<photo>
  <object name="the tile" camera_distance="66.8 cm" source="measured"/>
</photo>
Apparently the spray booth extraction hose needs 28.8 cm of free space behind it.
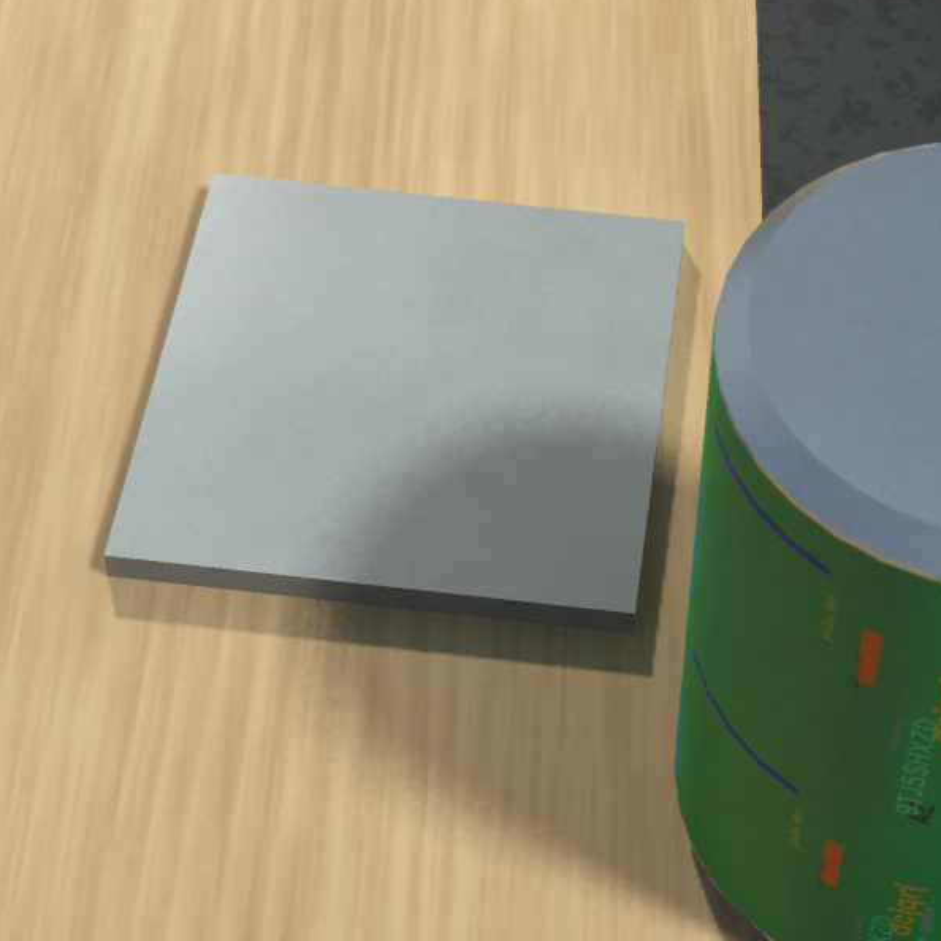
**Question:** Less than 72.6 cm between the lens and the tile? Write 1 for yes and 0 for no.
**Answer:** 1

